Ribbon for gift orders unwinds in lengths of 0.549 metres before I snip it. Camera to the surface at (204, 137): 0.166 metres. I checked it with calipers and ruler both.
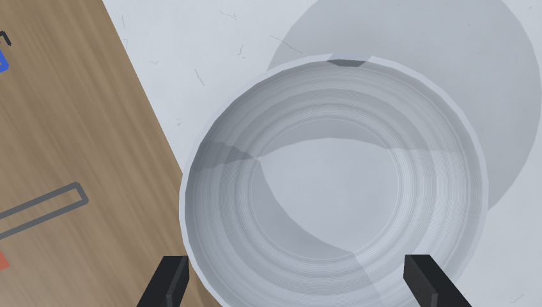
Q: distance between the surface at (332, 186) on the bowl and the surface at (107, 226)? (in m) 0.119 metres.
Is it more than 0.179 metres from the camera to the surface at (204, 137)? No.
